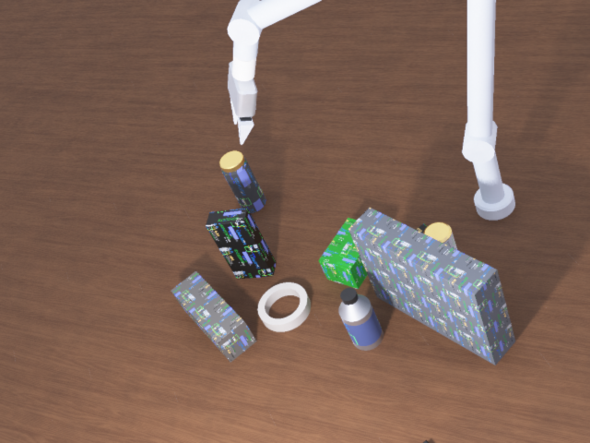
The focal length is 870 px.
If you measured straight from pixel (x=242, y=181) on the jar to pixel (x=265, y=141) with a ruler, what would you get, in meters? 0.26 m
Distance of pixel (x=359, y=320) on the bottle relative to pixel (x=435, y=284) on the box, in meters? 0.18 m
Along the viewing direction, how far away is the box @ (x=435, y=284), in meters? 1.48 m
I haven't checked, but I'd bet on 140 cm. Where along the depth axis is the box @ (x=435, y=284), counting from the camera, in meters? 1.48 m
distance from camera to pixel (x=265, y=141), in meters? 2.16 m
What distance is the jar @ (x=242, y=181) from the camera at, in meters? 1.93 m
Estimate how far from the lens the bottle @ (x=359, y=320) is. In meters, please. 1.58 m
